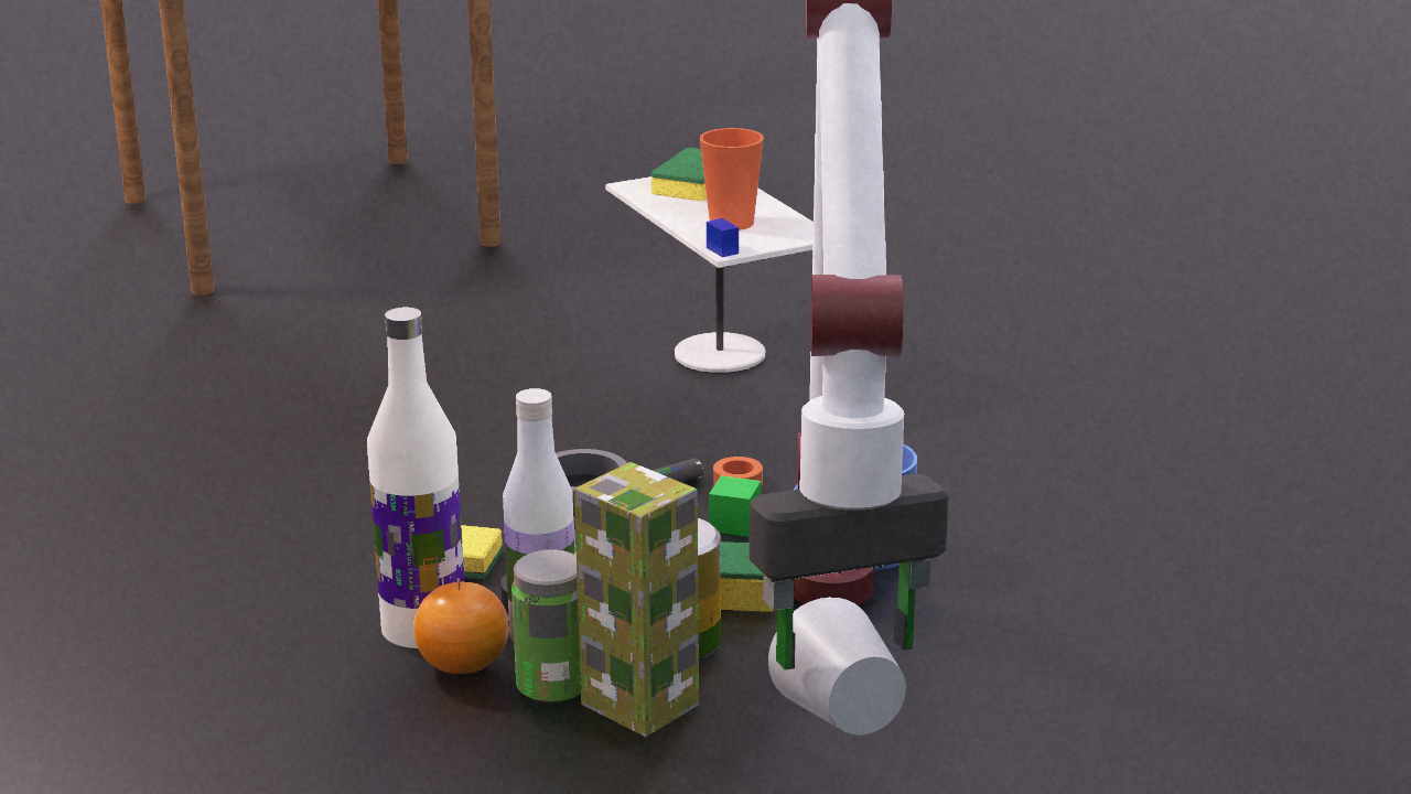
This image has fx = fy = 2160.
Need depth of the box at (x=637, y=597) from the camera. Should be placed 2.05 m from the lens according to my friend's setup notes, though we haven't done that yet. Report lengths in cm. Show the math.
True size ≈ 9.7 cm
Edge pixels: (577, 599), (696, 598)
Size in pixels = sqrt((696 - 577)^2 + (599 - 598)^2) = 119 px
Distance = focal length * true size / size in pixels = 2160 * 9.7 / 119 = 176.1 cm
